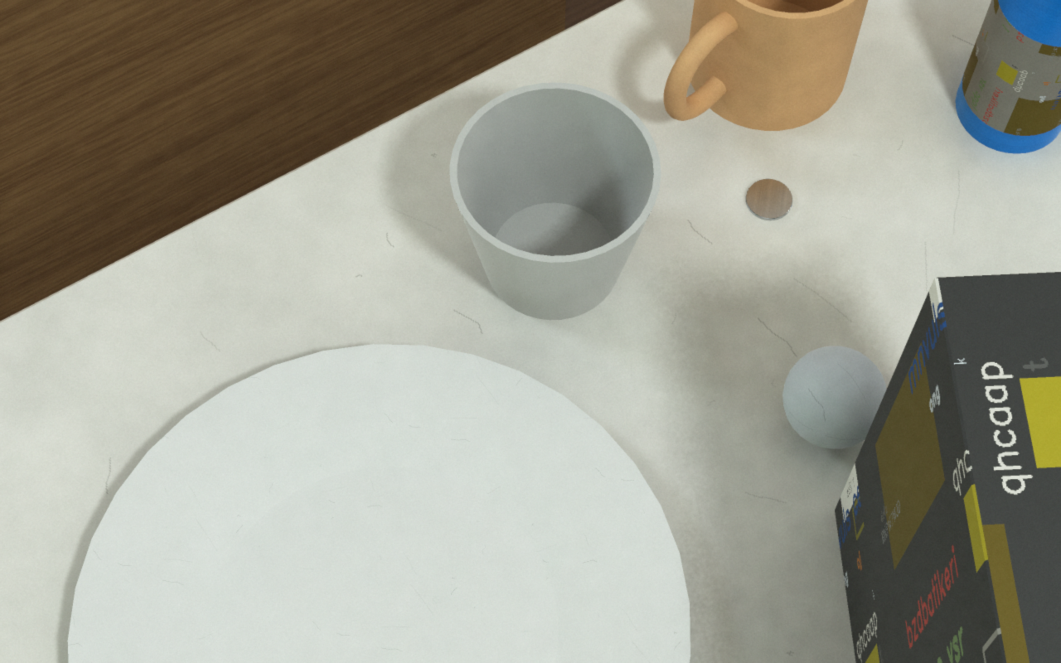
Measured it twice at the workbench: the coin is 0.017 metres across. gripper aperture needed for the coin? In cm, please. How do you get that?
Real size = 1.7 cm (as stated)
Answer: 1.7 cm
